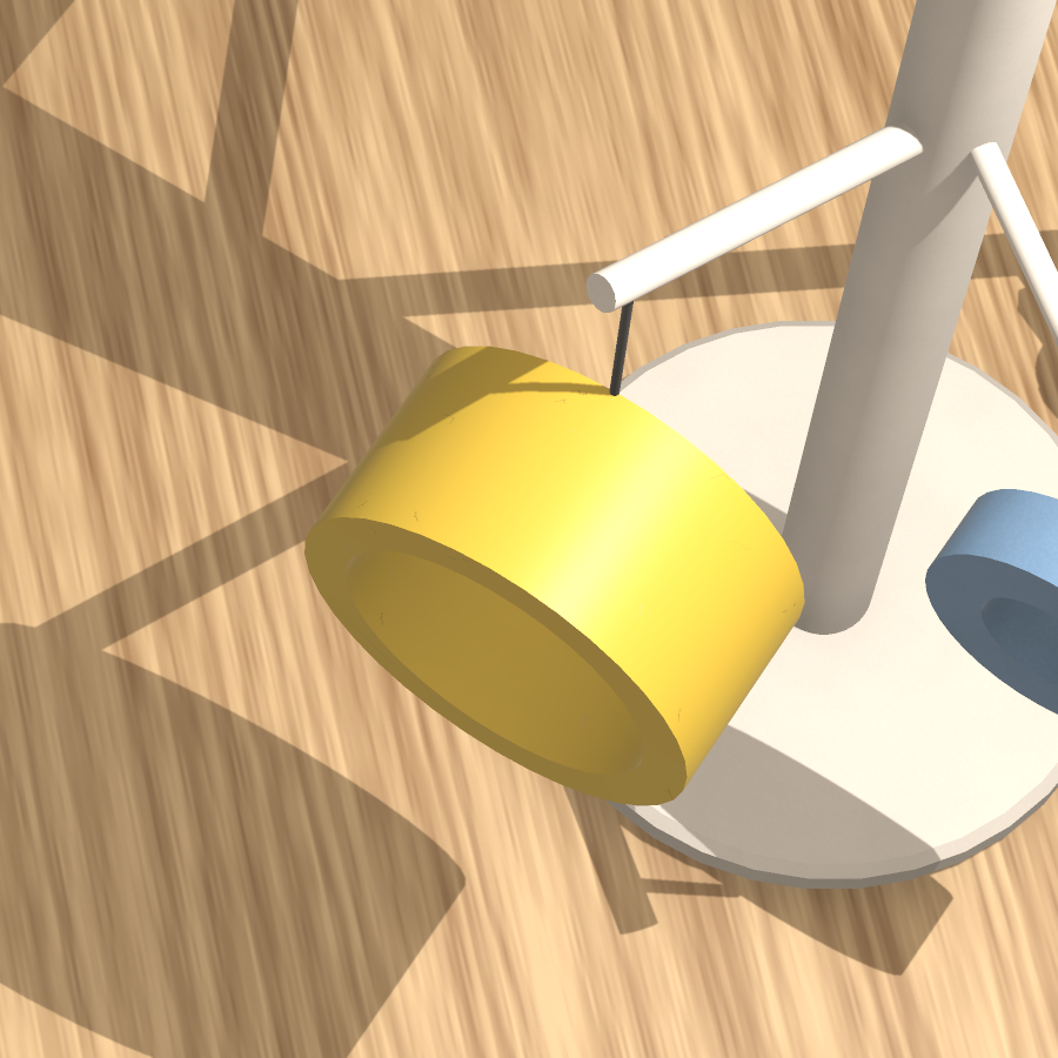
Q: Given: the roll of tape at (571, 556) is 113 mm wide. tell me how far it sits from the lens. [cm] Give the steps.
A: True size ~ 11.3 cm (your figure)
Edge pixels: (374, 443), (742, 702)
Size in pixels = sqrt((742 - 374)**2 + (702 - 443)**2) = 450 px
Focal length ~ 4380 px
Depth = focal length * true size / size in pixels = 4380 * 11.3 / 450 = 110.0 cm
